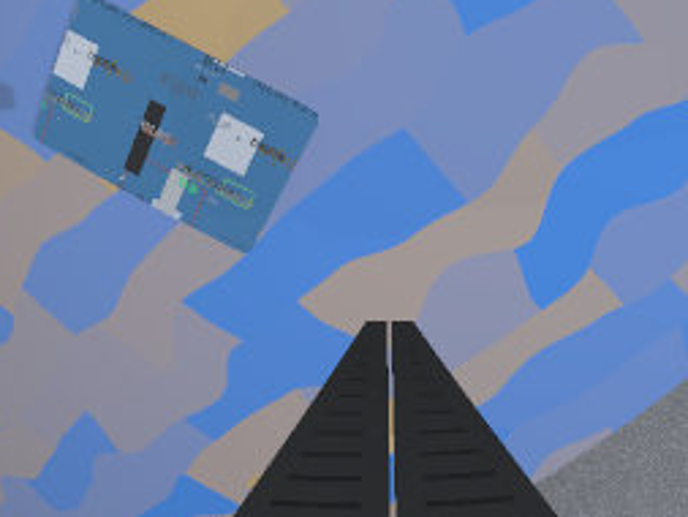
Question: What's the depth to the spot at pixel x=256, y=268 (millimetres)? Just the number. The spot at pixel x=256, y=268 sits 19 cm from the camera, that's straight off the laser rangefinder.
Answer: 190

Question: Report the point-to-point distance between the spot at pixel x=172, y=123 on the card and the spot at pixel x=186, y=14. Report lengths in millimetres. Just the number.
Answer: 34

